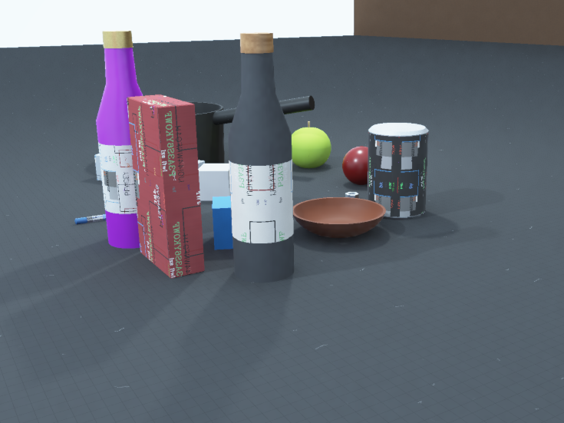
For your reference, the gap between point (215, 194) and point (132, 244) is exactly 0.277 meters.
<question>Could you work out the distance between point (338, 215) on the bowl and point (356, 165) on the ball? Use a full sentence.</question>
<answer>From point (338, 215) on the bowl to point (356, 165) on the ball it is 0.225 meters.</answer>
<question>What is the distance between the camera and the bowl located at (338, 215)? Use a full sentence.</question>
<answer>The camera depth at the bowl located at (338, 215) is 1.161 meters.</answer>
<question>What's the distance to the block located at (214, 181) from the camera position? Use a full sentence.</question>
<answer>Along the camera's viewing axis, the block located at (214, 181) is 1.294 meters out.</answer>
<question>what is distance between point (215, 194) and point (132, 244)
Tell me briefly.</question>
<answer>Straight-line distance, point (215, 194) to point (132, 244): 0.277 meters.</answer>
